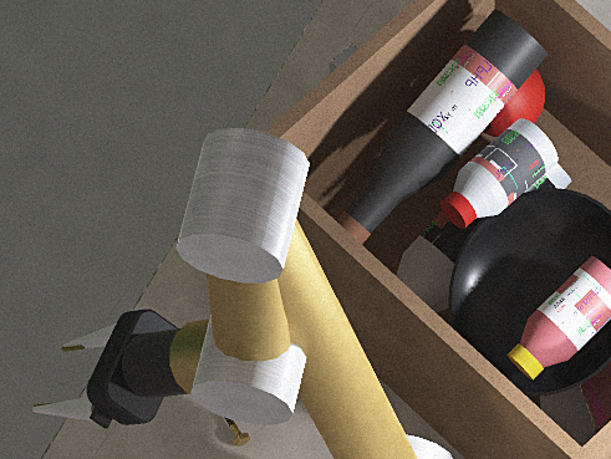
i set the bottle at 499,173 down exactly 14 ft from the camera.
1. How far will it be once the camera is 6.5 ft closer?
That would be 7.5 ft.
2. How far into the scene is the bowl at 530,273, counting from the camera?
14.2 ft from the camera.
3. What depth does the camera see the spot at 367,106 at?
The camera is 14.4 ft from the spot at 367,106.
